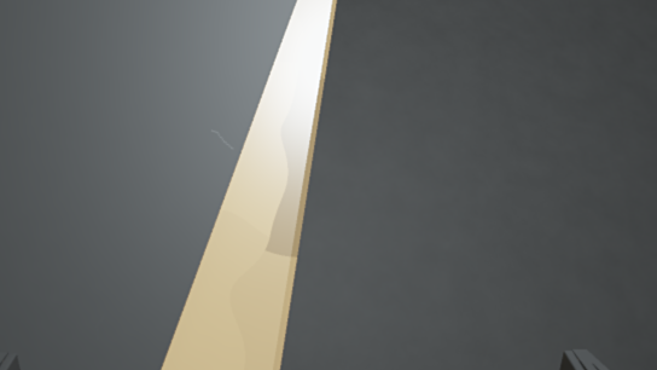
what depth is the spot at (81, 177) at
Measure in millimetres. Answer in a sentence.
The camera is 172 millimetres from the spot at (81, 177).
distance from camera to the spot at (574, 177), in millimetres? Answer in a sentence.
That's 1097 millimetres.
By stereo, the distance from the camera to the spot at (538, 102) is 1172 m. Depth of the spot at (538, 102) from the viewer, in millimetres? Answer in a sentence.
It looks closer to 1172 millimetres, so I'd double-check that 1172 m.
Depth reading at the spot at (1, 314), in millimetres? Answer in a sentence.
That's 149 millimetres.
